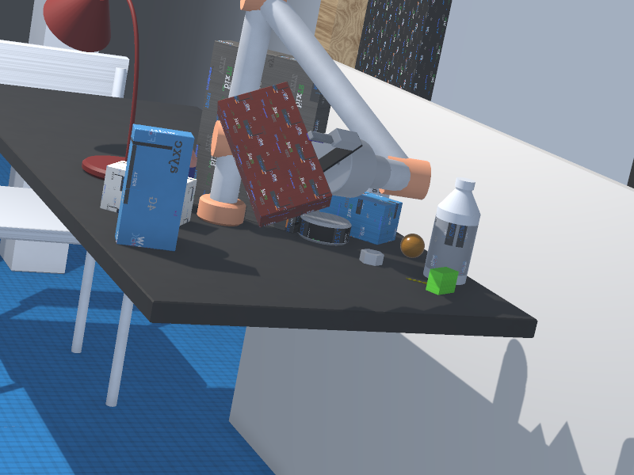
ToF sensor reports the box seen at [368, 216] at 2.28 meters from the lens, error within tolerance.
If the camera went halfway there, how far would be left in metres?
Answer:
1.14
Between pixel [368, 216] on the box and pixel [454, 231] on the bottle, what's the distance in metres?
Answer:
0.22
